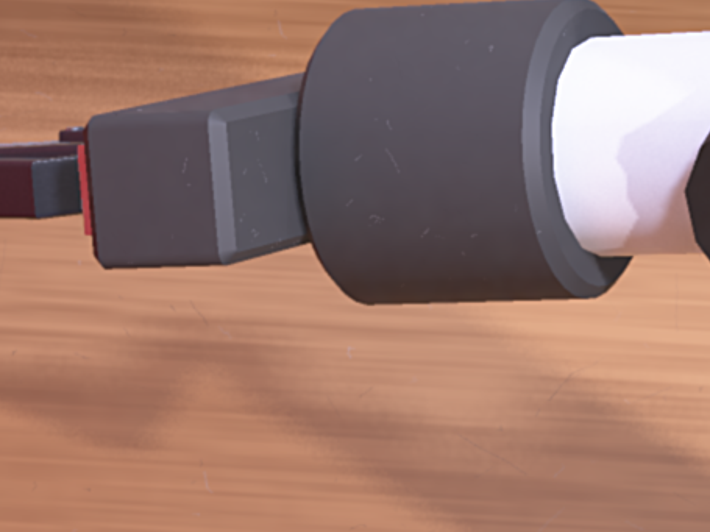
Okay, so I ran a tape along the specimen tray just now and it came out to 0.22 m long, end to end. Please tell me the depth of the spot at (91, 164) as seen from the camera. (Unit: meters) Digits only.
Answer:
1.22
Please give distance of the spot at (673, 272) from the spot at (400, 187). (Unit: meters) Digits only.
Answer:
0.32
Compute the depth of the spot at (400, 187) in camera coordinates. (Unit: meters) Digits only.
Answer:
1.22
